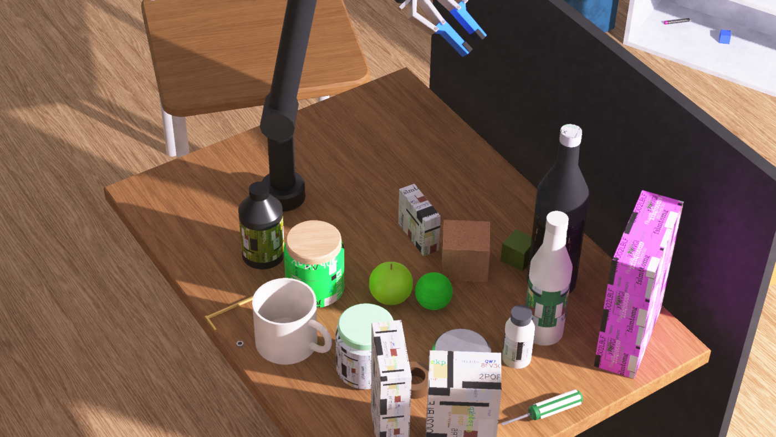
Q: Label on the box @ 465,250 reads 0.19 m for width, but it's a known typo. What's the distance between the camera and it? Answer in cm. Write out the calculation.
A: Physical size ≈ 7.2 cm
Endpoints: (441, 249), (489, 251)
Apparent size = sqrt((489 - 441)^2 + (251 - 249)^2) = 48 px
Focal length ≈ 1430 px
Depth = focal length * physical size / apparent size = 1430 * 7.2 / 48 = 214.5 cm
